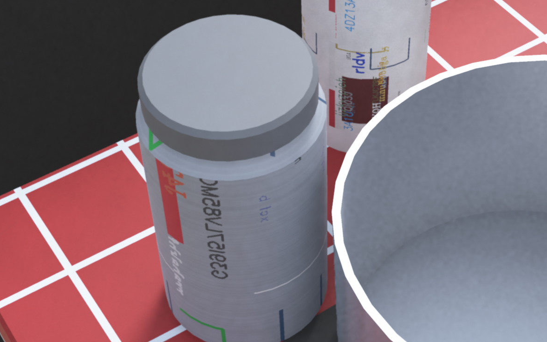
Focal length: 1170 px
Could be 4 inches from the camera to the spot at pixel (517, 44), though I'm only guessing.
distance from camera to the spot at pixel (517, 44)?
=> Roughly 25 inches.
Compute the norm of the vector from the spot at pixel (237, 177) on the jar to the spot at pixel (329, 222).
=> Roughly 6 inches.
